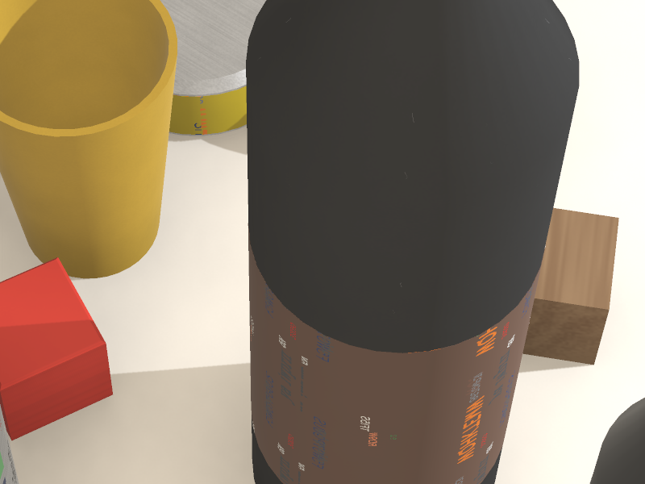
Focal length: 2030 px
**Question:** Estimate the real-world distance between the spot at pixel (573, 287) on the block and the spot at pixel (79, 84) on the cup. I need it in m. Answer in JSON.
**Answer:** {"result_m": 0.2}

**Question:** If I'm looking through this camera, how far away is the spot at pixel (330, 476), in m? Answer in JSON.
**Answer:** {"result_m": 0.65}

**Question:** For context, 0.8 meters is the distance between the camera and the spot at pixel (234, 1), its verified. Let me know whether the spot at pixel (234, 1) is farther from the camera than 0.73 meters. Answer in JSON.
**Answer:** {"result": true}

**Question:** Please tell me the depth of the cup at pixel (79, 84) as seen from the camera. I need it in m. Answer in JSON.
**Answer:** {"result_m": 0.76}

